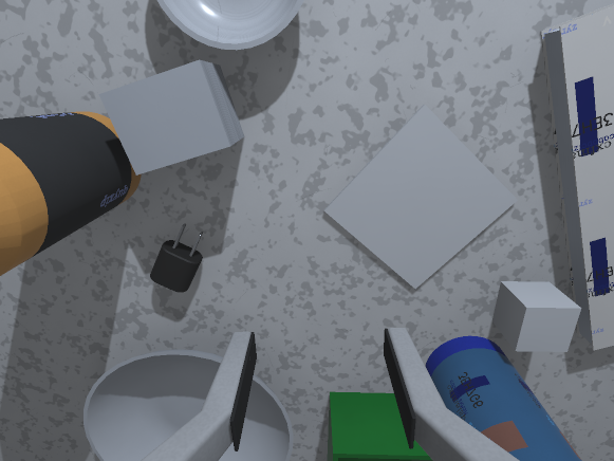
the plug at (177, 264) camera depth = 252 mm
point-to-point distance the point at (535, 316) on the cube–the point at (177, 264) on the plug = 243 mm
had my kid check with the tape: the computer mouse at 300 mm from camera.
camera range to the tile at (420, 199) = 249 mm
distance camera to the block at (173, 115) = 192 mm
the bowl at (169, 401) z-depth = 317 mm
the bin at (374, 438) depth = 274 mm
